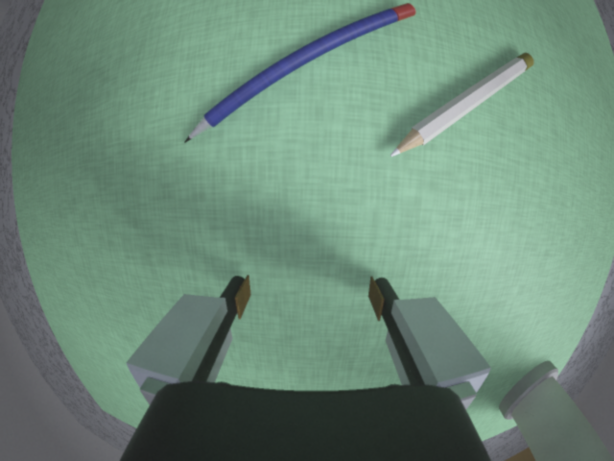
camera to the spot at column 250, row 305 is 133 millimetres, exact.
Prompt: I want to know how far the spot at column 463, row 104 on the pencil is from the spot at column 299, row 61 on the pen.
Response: ~82 millimetres

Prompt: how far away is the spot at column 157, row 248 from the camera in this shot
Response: ~126 millimetres

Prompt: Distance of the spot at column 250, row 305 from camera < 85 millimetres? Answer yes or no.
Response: no

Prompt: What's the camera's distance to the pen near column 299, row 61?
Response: ~91 millimetres

